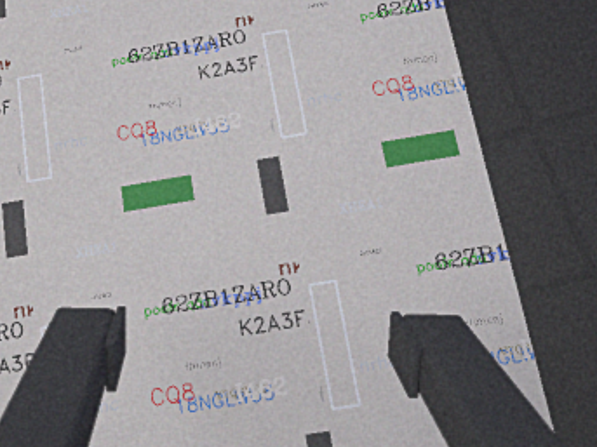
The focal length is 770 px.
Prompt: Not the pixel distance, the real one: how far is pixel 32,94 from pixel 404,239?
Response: 10.6 cm

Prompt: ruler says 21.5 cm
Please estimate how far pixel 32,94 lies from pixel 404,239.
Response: 21.5 cm

